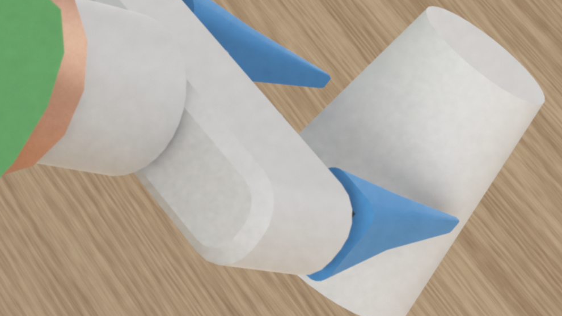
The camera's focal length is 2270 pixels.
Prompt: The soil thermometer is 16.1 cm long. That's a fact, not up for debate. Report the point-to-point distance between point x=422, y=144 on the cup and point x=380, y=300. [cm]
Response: about 6.6 cm

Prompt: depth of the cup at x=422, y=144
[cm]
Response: about 85.4 cm

